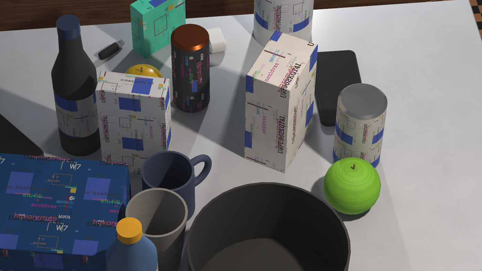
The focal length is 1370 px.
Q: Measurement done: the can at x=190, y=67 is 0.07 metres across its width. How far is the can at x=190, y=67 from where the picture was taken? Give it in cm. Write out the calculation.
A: True span = 7.0 cm (from the question)
Edges: (171, 68), (209, 67)
Span in the image = sqrt((209 - 171)^2 + (68 - 67)^2) = 38 px
Distance = focal length * true span / span in the image = 1370 * 7.0 / 38 = 252.4 cm
